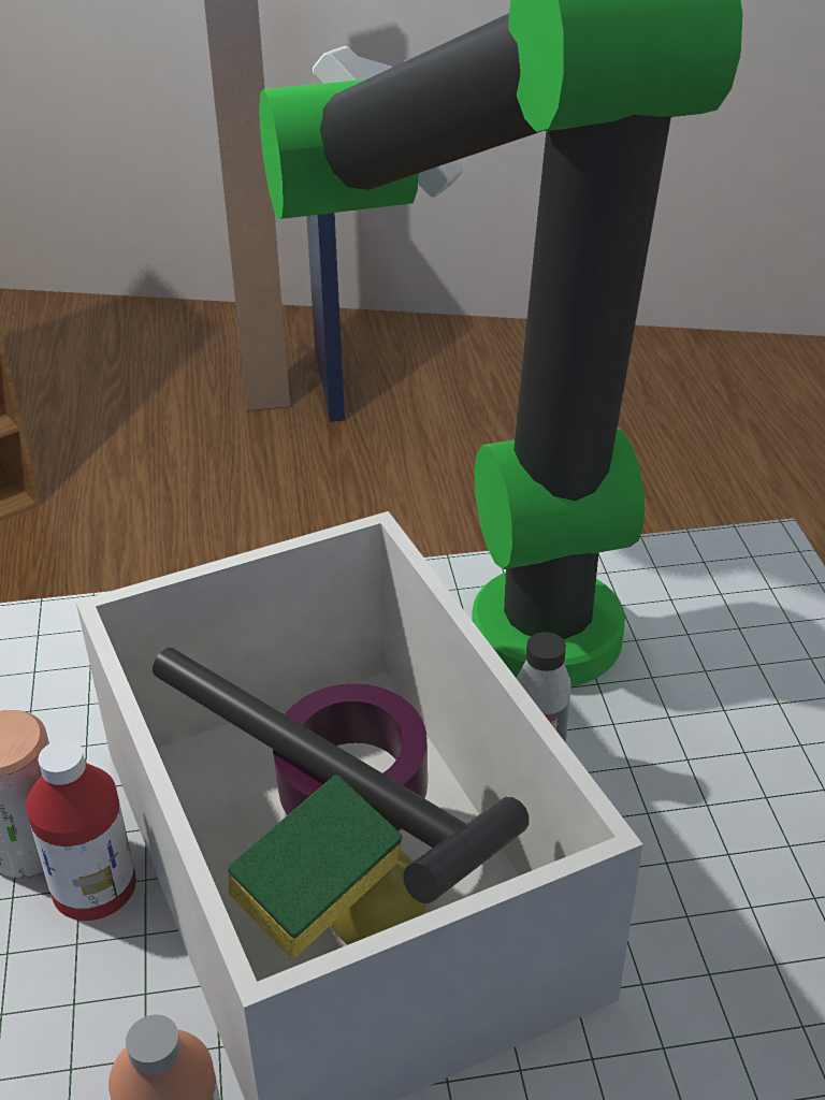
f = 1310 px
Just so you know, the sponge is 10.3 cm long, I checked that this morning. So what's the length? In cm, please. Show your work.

True span ~ 10.3 cm (from the question)
There's nothing to calculate: the length is 10.3 cm.
